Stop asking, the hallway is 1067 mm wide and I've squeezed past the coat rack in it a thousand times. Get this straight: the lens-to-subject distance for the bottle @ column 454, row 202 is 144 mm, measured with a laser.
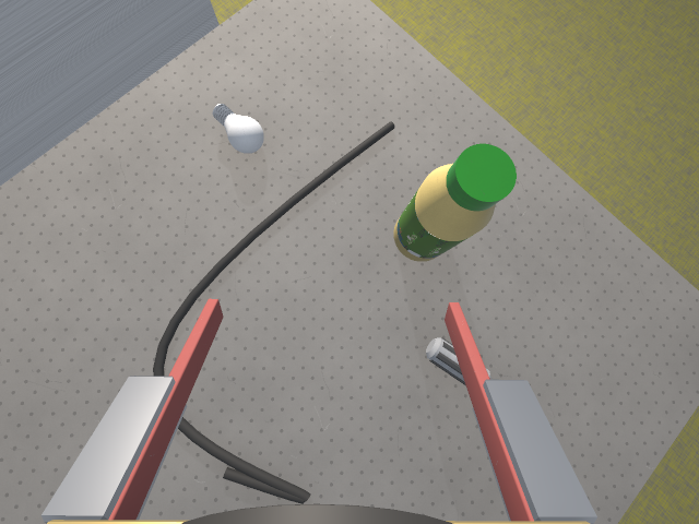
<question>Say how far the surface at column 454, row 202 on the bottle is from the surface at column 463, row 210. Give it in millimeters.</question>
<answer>From the surface at column 454, row 202 on the bottle to the surface at column 463, row 210 it is 5 mm.</answer>
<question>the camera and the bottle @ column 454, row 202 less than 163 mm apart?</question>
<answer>yes</answer>
